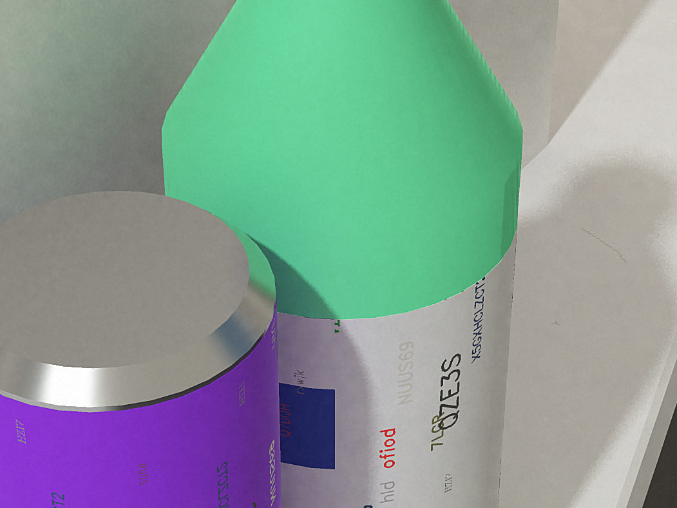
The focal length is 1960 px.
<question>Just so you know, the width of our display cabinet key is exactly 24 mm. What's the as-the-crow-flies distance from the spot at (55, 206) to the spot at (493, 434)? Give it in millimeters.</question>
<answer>108 mm.</answer>
